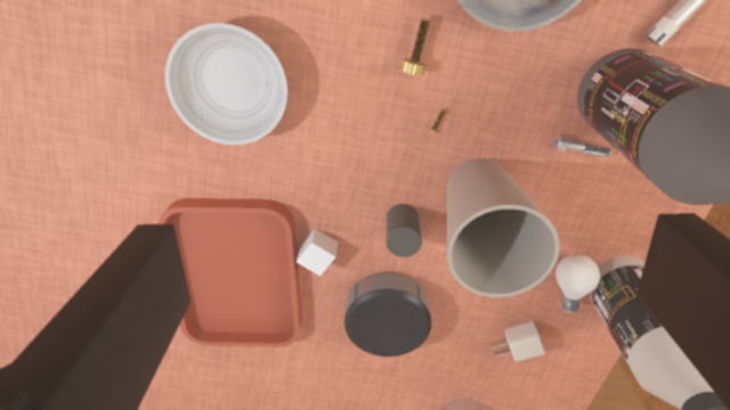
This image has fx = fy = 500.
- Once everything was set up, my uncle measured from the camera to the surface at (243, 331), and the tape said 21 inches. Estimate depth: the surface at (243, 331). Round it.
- 21 inches
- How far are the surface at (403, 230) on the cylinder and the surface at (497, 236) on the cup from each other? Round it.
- 3 inches
